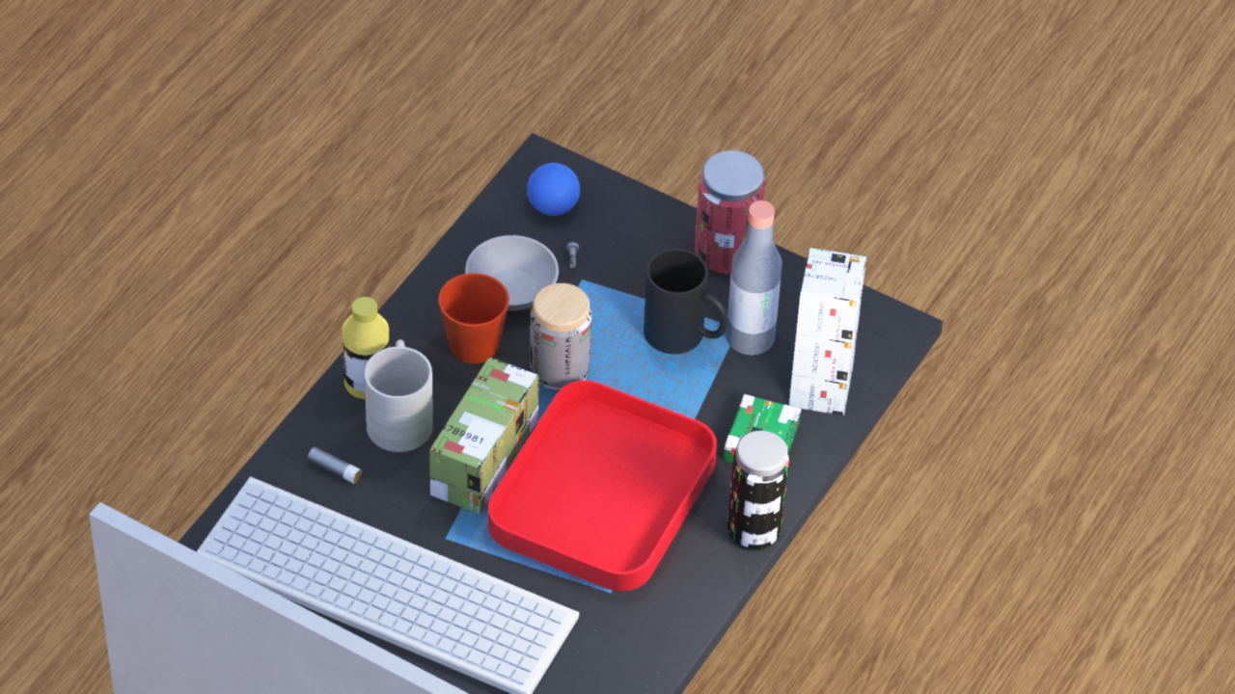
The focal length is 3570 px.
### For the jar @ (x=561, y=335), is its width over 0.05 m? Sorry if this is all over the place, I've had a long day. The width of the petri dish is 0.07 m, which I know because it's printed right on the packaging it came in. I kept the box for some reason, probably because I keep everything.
yes

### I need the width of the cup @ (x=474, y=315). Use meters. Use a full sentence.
The cup @ (x=474, y=315) measures 0.07 m across.

